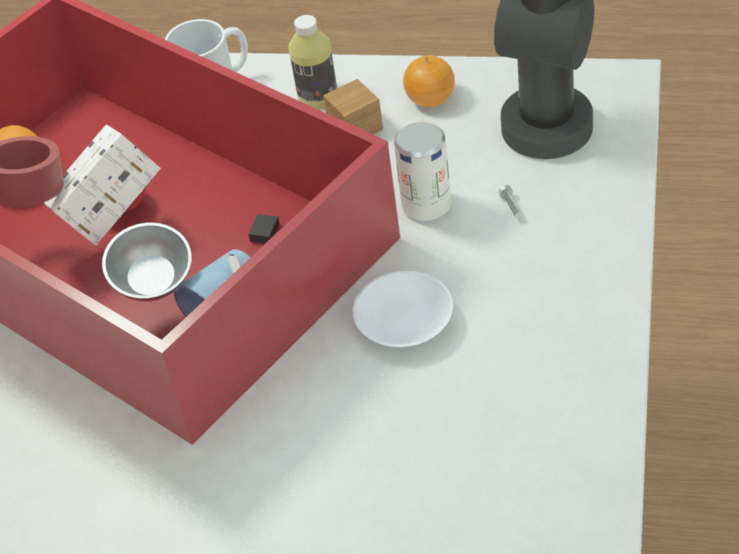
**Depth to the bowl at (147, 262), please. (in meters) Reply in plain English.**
It's roughly 1.82 metres from the lens.

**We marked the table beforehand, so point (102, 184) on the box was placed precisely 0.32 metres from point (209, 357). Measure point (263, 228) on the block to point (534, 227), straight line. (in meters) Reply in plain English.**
It comes to 0.35 metres.

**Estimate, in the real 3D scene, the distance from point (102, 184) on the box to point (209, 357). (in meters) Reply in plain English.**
No need to estimate: it's 0.32 metres.

